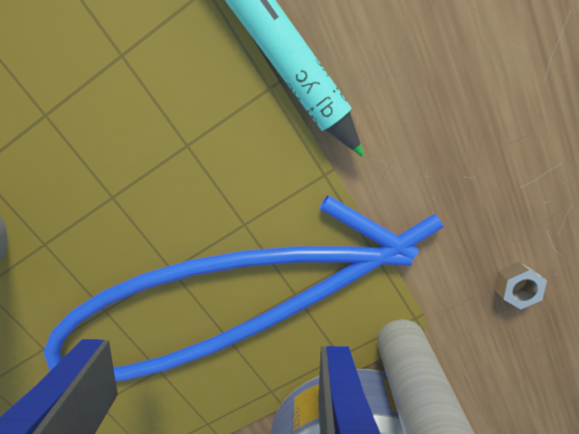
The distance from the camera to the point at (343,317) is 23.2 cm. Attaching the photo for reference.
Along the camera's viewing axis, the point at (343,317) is 23.2 cm out.
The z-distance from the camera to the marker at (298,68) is 17.2 cm.
